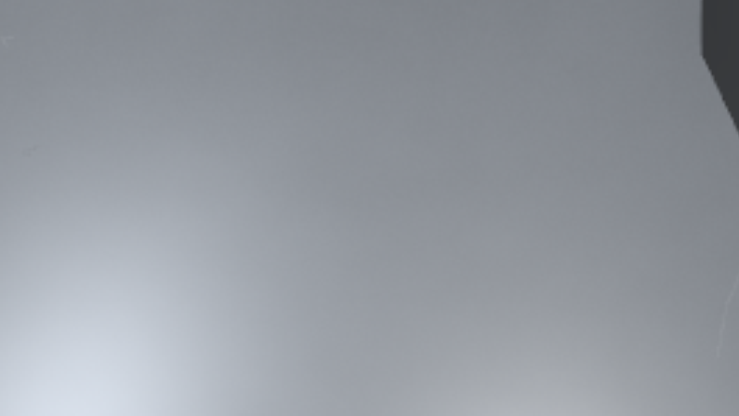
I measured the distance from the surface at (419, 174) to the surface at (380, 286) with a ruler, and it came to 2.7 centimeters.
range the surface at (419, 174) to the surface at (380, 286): 2.7 centimeters.
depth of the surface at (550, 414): 25.8 centimeters.
